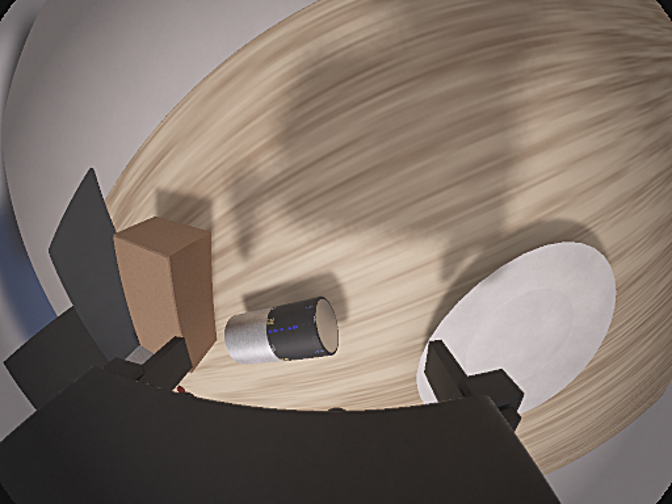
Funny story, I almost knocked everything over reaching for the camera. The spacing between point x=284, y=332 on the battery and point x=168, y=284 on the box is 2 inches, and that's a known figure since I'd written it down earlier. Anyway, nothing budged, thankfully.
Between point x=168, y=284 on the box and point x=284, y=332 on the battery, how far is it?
The distance from point x=284, y=332 on the battery to point x=168, y=284 on the box is 2 inches.
